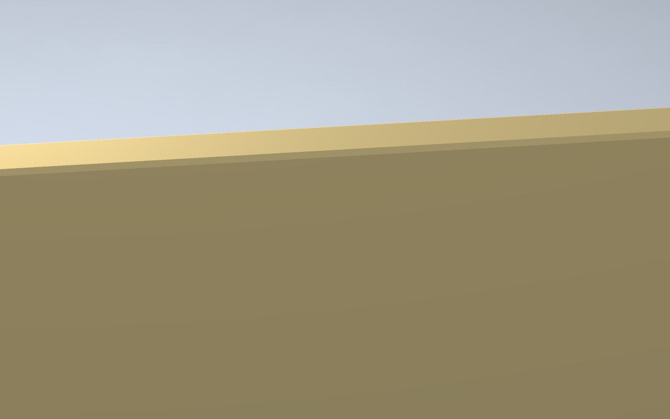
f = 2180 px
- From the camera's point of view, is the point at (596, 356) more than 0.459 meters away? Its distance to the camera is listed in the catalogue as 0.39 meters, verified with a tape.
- No.
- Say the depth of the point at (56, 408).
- 0.388 meters.
